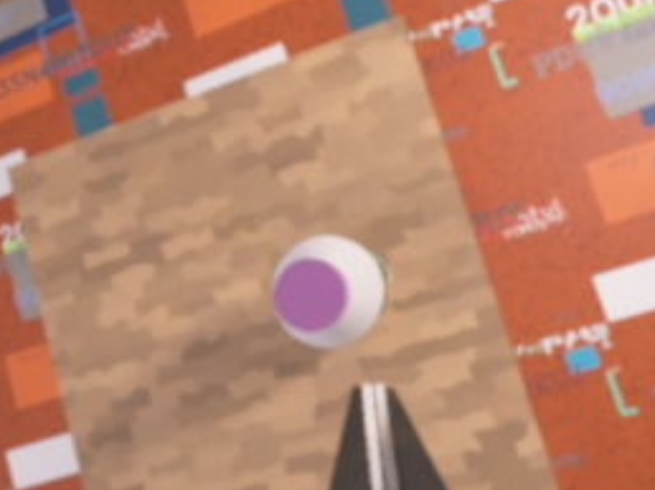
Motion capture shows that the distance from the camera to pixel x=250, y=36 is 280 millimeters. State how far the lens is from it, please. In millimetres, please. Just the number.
280
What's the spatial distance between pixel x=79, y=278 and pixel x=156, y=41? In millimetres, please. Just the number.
148
